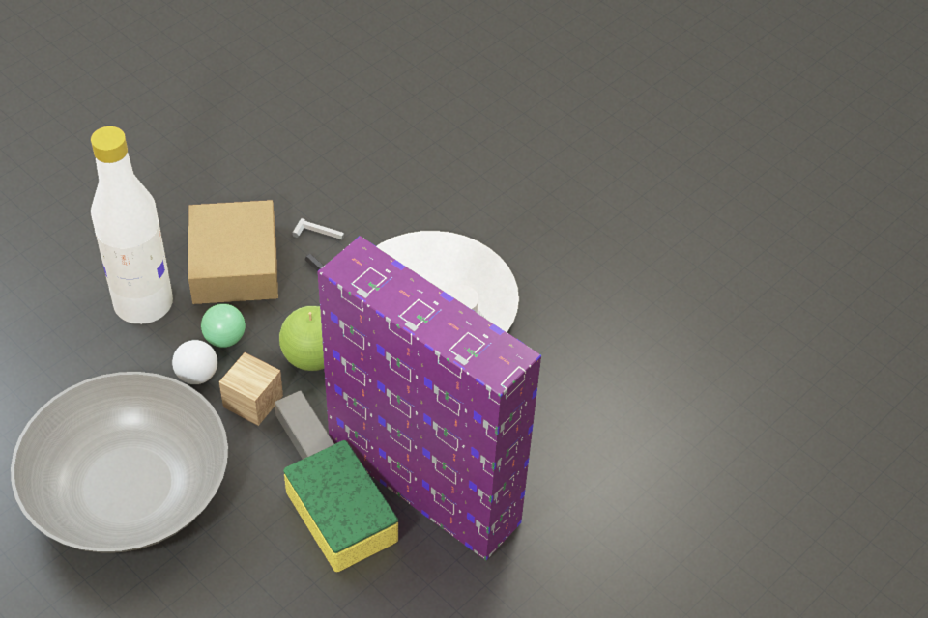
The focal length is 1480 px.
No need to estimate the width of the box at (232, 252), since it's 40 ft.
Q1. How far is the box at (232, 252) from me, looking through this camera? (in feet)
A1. 4.9 ft.

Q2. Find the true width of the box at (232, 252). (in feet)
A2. 40 ft can't be right. It looks like about 0.3 ft.

